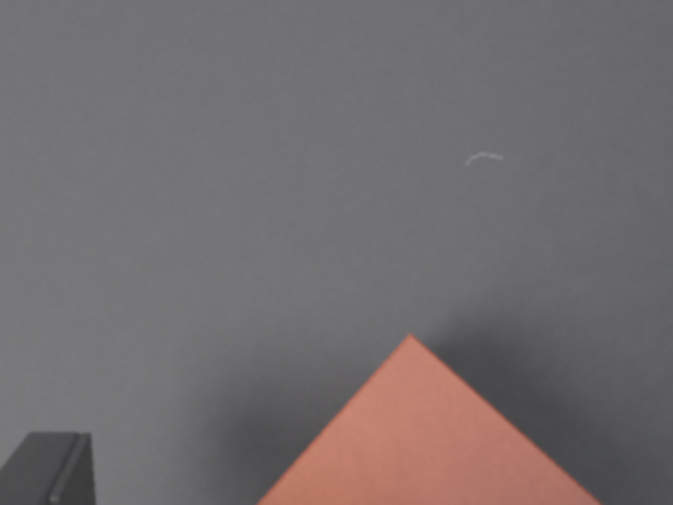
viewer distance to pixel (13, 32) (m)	0.186
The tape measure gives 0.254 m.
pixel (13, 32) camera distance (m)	0.254
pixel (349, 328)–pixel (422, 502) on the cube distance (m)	0.062
